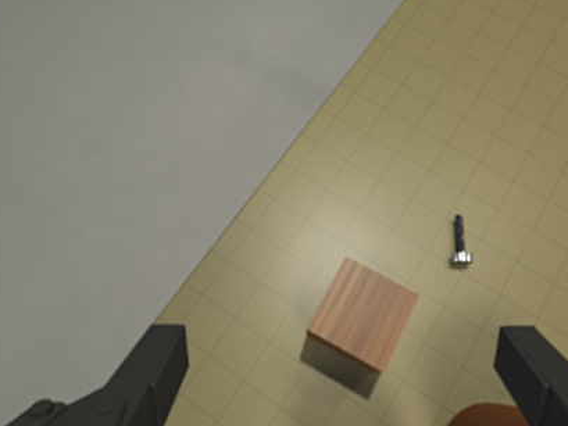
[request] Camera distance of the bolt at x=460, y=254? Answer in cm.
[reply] 30.1cm
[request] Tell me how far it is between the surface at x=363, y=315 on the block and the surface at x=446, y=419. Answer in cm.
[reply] 9.8cm
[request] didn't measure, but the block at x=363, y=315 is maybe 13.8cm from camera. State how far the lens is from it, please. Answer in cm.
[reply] 25.3cm
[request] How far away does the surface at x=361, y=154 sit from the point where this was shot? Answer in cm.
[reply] 34.6cm
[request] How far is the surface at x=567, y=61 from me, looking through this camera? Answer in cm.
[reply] 37cm
